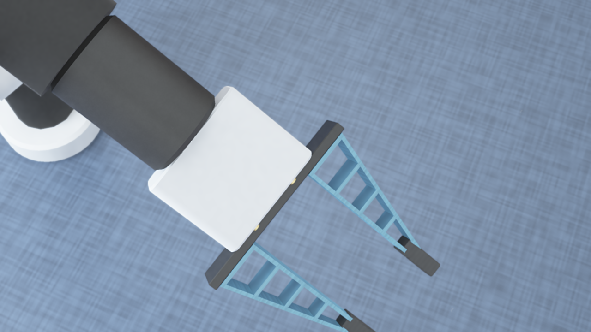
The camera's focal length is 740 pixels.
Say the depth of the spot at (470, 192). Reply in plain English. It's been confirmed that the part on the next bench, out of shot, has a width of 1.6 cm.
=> The spot at (470, 192) sits about 79.5 cm away.
